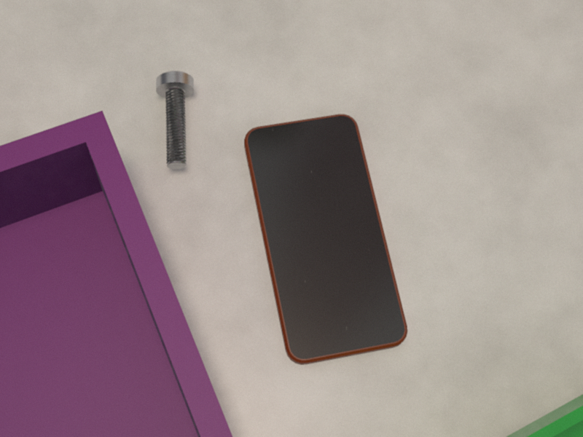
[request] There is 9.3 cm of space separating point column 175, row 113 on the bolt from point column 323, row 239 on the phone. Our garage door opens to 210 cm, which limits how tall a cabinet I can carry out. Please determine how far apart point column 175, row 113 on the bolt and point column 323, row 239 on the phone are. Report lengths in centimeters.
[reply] 9.3 cm.
